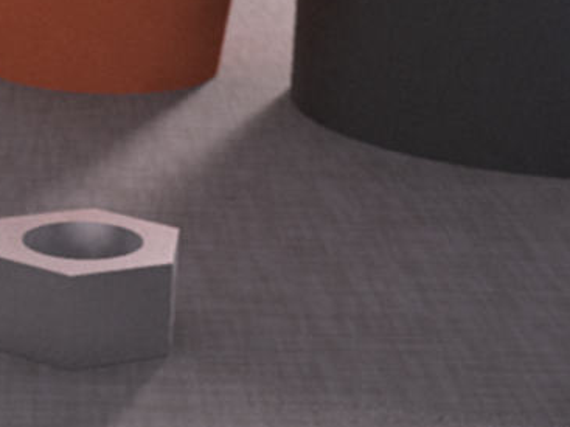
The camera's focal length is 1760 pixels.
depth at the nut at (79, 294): 22.9 cm
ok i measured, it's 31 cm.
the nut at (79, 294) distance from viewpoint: 31 cm
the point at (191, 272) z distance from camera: 36.9 cm
